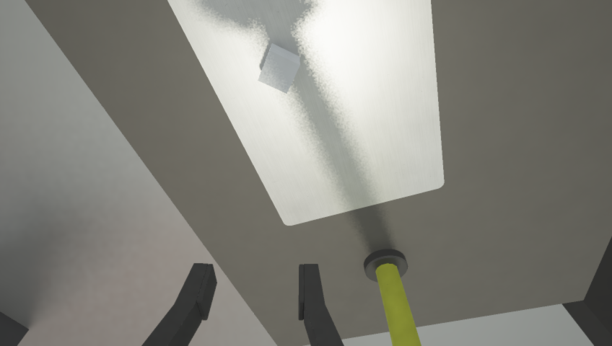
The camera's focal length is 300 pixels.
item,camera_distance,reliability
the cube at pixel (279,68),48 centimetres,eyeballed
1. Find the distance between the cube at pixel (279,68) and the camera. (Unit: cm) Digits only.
36.1
